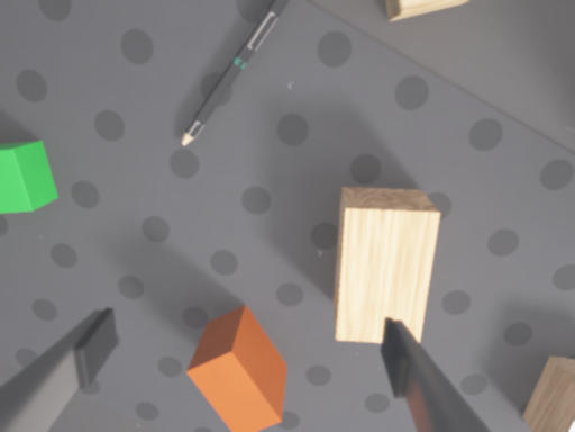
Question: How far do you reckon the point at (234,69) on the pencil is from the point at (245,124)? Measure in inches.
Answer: 1.2 inches

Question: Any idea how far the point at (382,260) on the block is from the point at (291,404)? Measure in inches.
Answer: 5.9 inches

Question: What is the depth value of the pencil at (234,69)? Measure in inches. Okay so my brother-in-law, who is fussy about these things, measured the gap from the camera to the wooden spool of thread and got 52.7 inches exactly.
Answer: 8.7 inches

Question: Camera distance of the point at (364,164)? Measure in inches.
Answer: 9.4 inches

